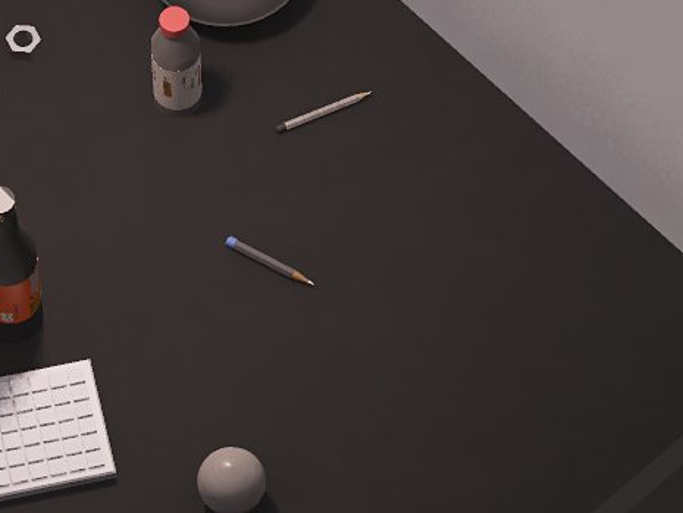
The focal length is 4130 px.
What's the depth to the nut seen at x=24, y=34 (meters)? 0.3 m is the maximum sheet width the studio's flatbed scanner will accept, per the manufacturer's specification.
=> 4.3 m
